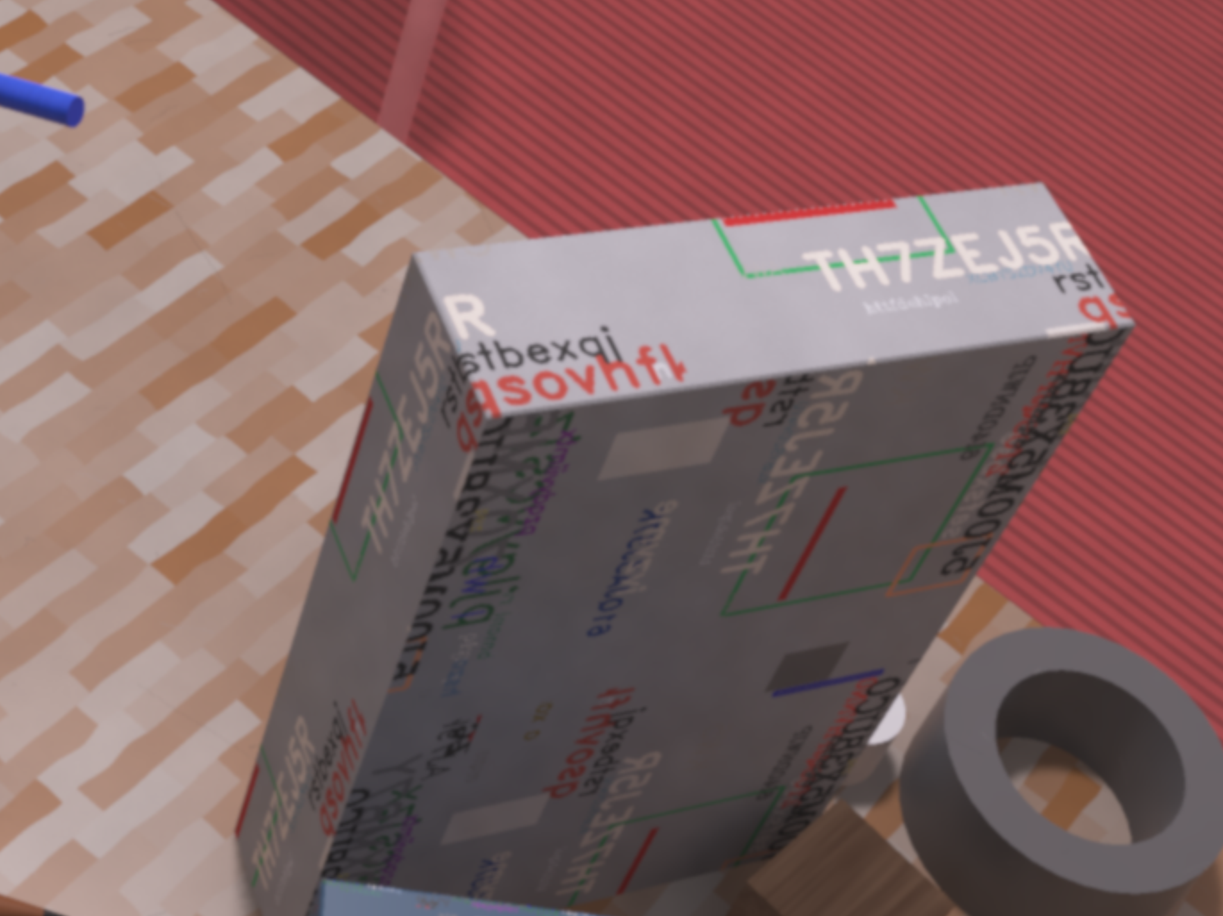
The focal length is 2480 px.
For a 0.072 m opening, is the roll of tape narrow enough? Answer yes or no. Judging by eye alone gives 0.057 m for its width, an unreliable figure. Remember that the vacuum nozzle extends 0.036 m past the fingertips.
no

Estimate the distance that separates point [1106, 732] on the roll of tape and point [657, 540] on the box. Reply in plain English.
roughly 0.339 m

